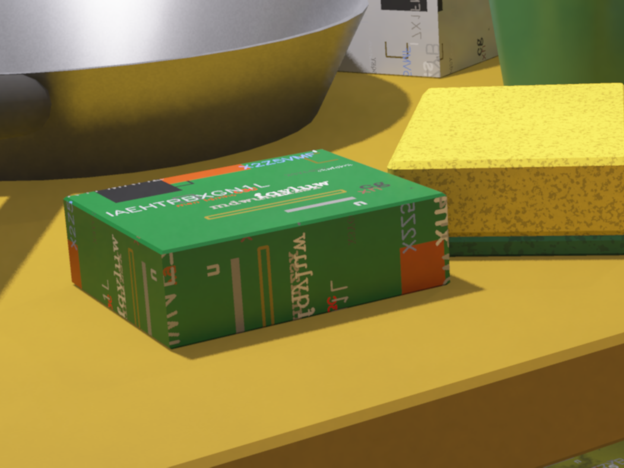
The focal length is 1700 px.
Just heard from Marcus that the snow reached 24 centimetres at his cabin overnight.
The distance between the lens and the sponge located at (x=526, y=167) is 49.8 centimetres.
